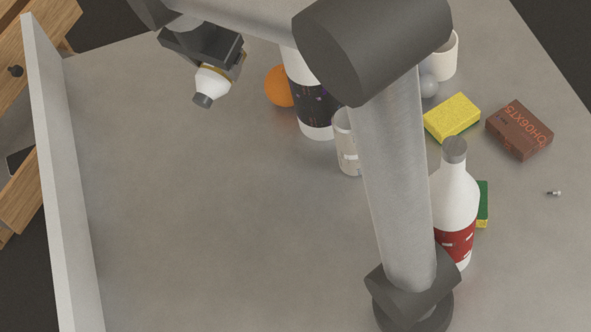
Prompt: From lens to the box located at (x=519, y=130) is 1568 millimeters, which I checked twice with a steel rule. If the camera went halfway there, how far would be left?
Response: 784 millimeters

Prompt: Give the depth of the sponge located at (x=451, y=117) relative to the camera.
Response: 1595 millimeters

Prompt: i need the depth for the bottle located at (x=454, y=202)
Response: 1195 millimeters

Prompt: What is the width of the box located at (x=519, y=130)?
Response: 134 millimeters

